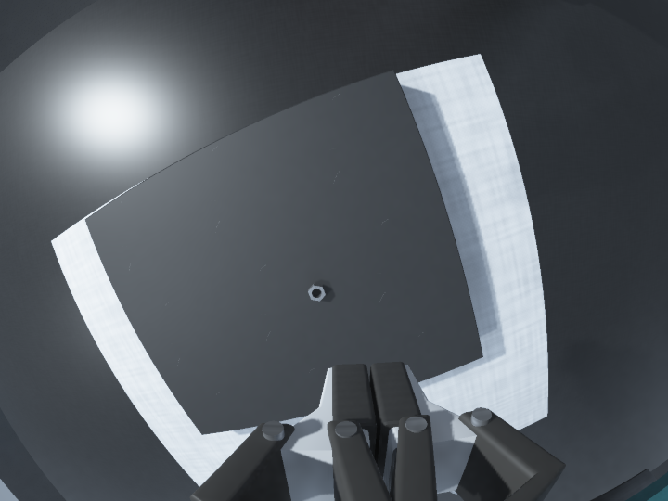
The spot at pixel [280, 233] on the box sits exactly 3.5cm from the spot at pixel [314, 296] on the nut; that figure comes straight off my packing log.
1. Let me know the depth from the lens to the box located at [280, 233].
15.4cm.
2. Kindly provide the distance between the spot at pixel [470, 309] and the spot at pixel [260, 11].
20.4cm.
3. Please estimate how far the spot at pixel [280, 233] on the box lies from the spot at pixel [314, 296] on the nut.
3.5cm.
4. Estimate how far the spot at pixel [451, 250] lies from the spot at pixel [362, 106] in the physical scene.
8.1cm.
